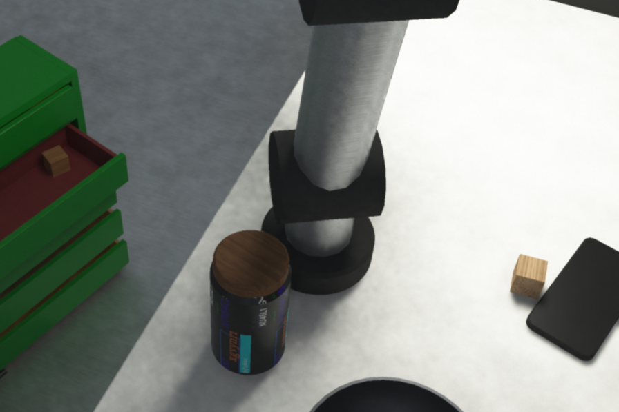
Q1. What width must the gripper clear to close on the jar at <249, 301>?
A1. 69mm

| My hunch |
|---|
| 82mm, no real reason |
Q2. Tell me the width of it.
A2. 69mm

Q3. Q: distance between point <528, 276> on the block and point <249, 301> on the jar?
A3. 314mm

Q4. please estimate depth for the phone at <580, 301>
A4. 911mm

